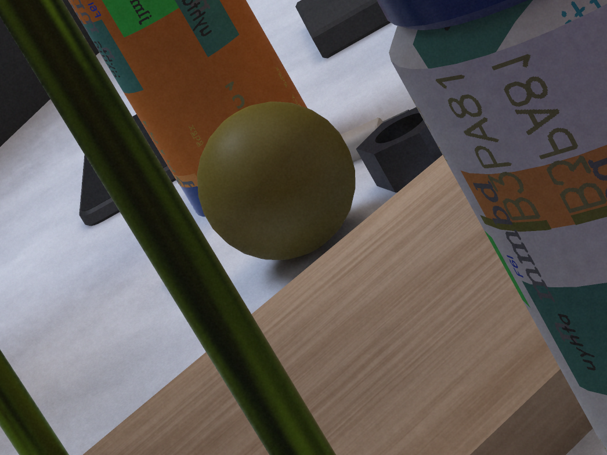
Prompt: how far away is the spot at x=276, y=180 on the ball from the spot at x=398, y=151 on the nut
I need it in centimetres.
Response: 5.7

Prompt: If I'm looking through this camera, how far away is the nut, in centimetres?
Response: 63.6

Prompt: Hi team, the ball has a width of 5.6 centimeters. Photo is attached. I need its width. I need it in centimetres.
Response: 5.6

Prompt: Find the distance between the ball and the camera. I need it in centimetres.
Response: 60.8

